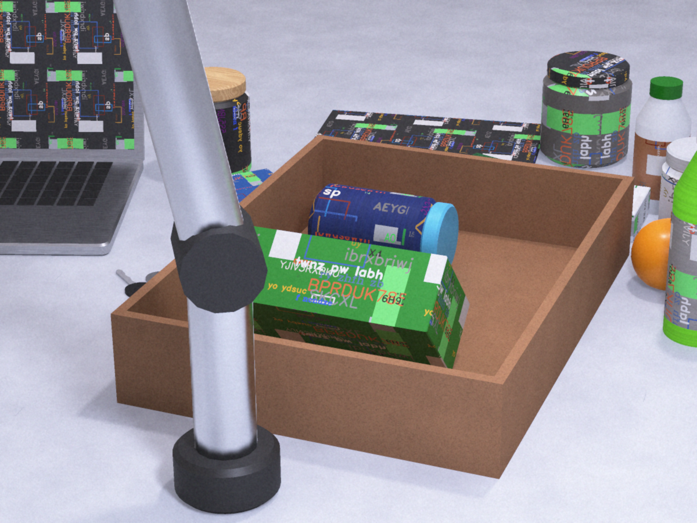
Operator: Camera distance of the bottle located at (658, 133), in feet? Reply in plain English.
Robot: It's 5.1 ft away.
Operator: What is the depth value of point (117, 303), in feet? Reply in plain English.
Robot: About 4.7 ft from the camera.
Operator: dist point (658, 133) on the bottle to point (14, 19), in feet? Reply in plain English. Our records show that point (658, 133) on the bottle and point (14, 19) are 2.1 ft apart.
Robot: It comes to 2.1 ft.
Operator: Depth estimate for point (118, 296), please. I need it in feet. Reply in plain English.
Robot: It's 4.7 ft away.
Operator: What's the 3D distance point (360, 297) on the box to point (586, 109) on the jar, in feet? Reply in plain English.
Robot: 1.7 ft
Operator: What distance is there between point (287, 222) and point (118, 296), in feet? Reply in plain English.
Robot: It comes to 0.6 ft.
